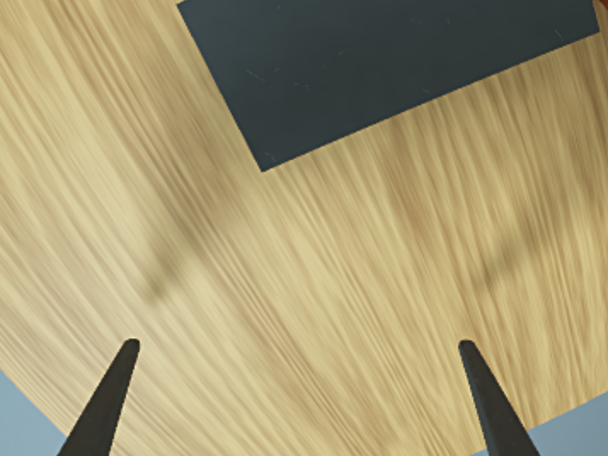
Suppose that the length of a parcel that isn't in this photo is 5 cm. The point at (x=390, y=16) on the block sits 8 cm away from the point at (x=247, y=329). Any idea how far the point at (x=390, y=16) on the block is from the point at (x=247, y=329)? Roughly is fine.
Straight line: 8 cm.

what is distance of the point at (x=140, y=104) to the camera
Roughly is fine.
10 cm from the camera.

